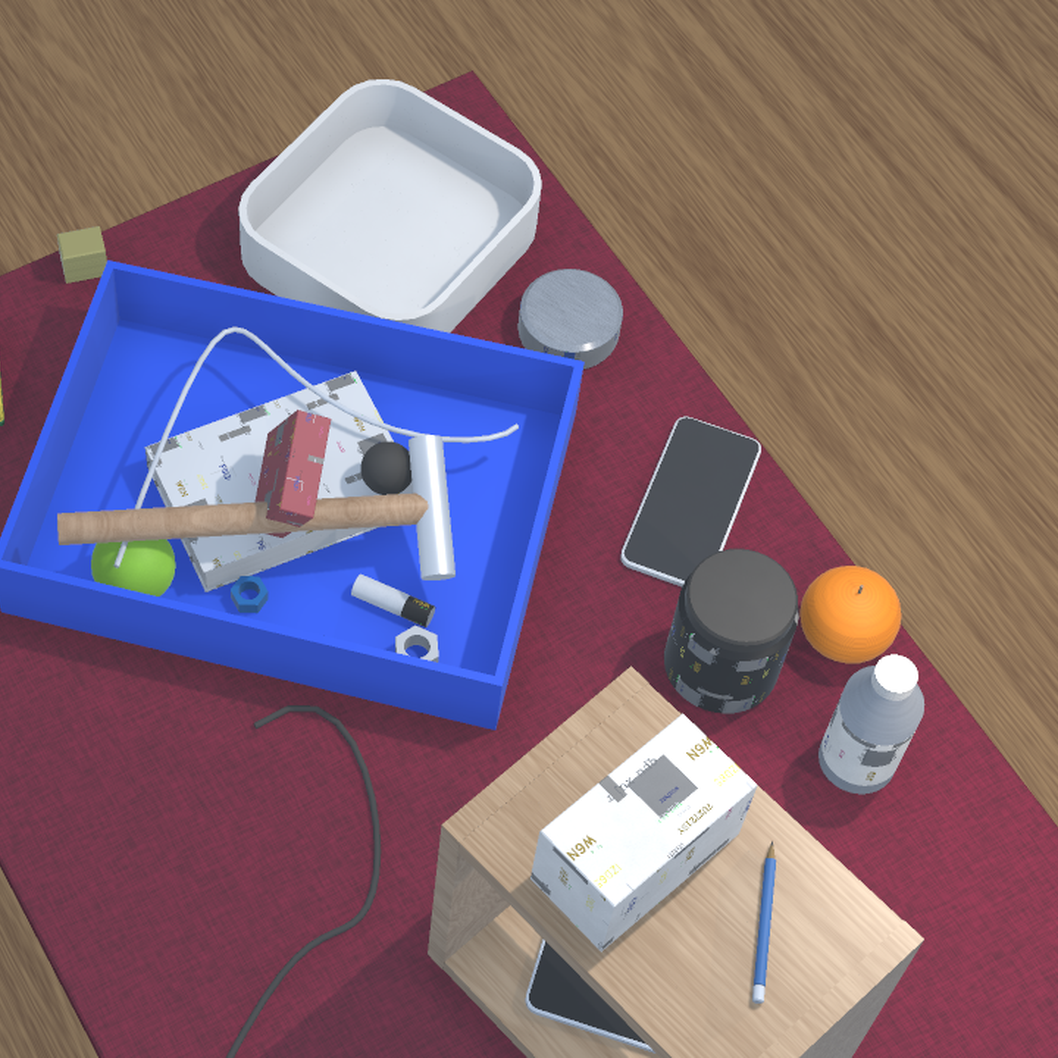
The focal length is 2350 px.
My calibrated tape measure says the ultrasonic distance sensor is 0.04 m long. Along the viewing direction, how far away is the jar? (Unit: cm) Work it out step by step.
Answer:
True span ≈ 13.1 cm
Edge pixels: (709, 711), (755, 551)
Apparent span = √((755 − 709)² + (711 − 551)²) = 166 px
Distance = focal length × true span / apparent span = 2350 × 13.1 / 166 = 185.5 cm
